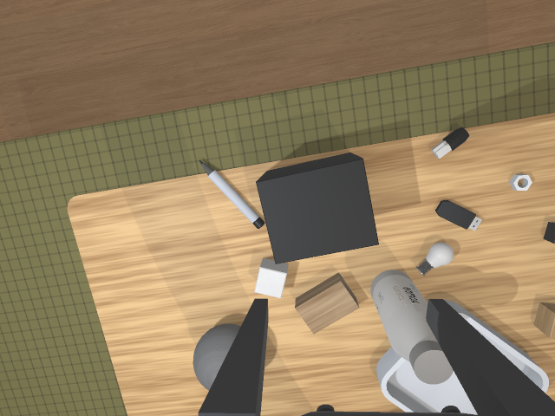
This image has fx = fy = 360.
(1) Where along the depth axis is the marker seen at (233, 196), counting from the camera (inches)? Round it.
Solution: 16 inches
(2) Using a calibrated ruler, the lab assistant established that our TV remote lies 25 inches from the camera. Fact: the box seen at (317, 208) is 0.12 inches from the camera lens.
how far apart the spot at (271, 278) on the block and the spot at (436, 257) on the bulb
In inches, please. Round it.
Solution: 7 inches
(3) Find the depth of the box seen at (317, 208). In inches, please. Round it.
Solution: It looks closer to 12 inches, so I'd double-check that 0.12 inches.
